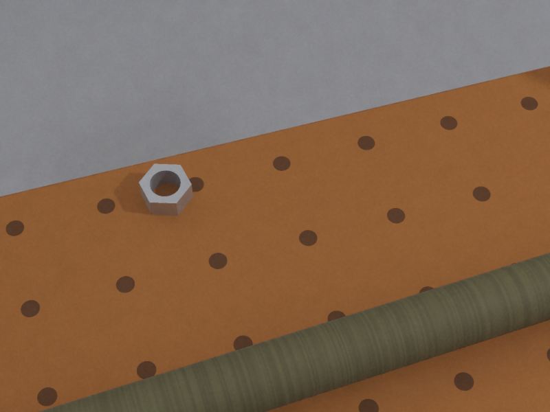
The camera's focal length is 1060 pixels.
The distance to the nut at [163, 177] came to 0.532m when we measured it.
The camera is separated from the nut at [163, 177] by 0.532m.
